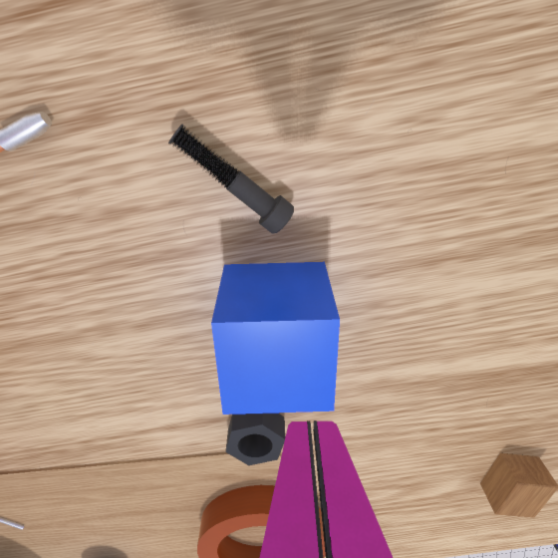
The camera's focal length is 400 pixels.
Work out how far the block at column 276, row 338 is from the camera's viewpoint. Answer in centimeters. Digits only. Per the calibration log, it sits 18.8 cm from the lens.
18.8

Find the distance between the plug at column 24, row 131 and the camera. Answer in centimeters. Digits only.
18.7

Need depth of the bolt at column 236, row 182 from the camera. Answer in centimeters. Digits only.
19.6

